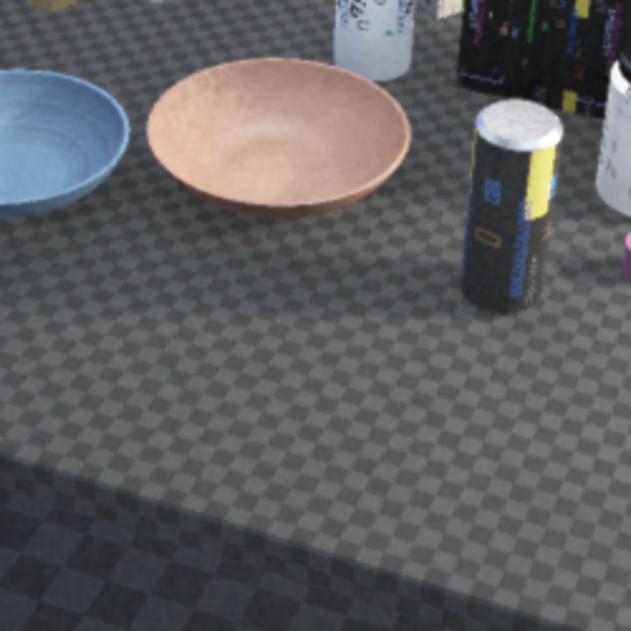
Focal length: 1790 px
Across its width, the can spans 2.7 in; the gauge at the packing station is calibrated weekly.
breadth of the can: 2.7 in
